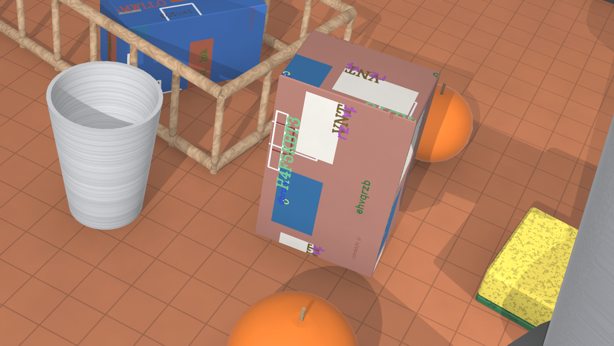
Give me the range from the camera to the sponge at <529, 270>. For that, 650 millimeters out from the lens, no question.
650 millimeters.
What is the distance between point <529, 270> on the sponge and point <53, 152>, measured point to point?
Approx. 379 millimeters.
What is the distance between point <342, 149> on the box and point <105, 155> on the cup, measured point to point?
Approx. 159 millimeters.
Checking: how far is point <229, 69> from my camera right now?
Approx. 811 millimeters.
